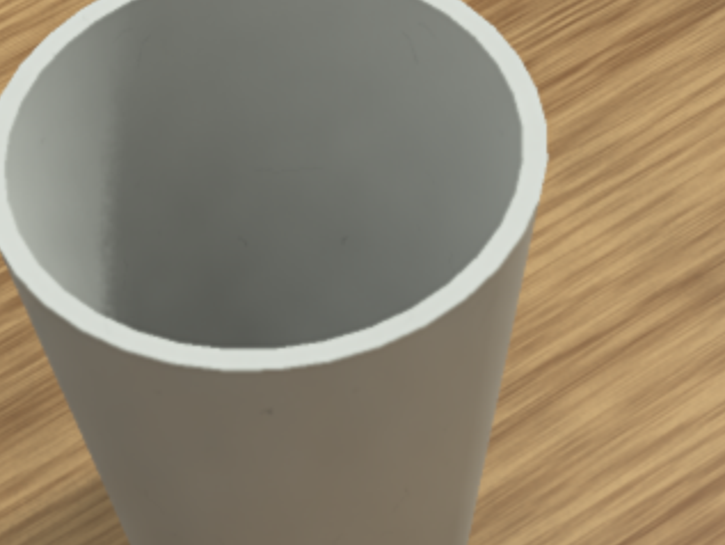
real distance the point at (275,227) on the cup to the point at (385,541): 54 millimeters.
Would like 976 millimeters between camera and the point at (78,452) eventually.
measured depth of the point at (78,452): 410 millimeters.
